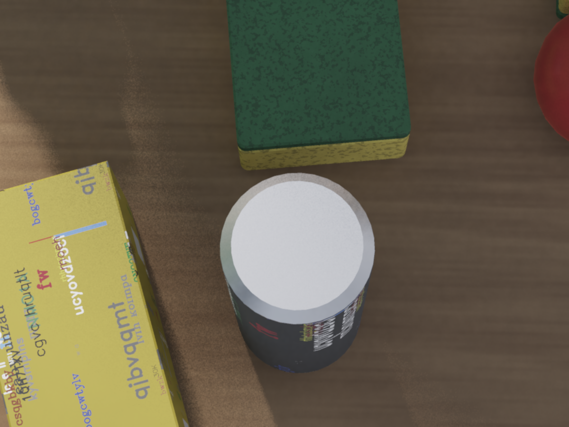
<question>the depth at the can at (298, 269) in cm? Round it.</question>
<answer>47 centimetres</answer>
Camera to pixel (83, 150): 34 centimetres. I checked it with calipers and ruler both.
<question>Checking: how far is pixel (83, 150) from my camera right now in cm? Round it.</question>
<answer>34 centimetres</answer>
